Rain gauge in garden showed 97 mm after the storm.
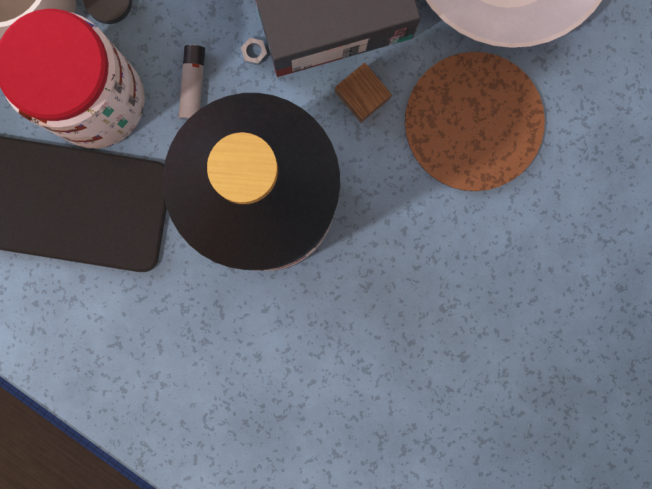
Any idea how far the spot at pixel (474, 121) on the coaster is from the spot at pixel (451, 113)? About 17 mm.
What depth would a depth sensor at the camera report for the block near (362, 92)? About 806 mm.
